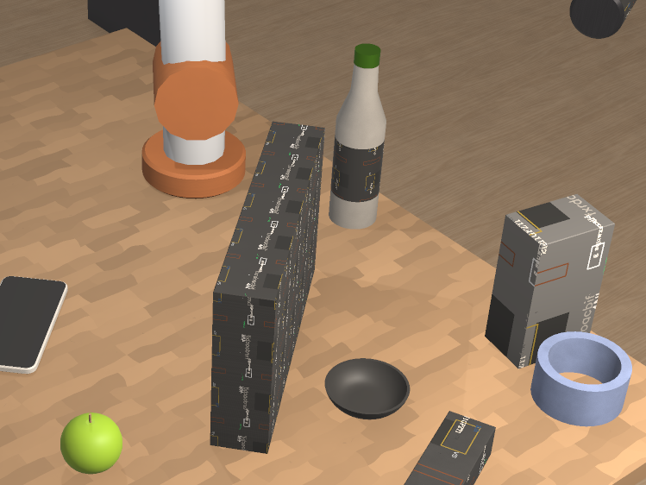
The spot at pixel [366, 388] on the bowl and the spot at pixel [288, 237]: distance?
Approximately 0.21 m.
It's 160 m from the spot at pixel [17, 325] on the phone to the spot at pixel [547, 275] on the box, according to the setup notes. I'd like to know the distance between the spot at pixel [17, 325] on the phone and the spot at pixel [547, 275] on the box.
160 m can't be right. It looks like about 0.58 m.
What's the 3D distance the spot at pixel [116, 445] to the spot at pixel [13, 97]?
approx 0.77 m
